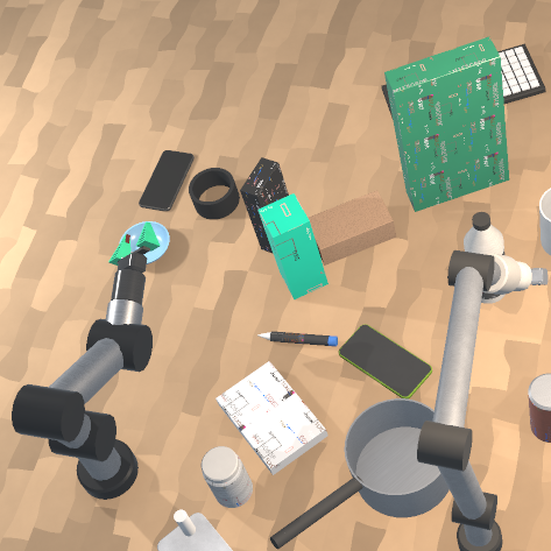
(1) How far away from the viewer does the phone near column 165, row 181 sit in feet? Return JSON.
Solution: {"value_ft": 8.2}
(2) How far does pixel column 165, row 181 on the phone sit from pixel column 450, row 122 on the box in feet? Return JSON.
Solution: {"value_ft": 2}
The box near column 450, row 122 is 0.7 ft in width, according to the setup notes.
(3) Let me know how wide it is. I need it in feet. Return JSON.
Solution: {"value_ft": 0.7}
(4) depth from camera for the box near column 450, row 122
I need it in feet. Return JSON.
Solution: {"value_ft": 7.8}
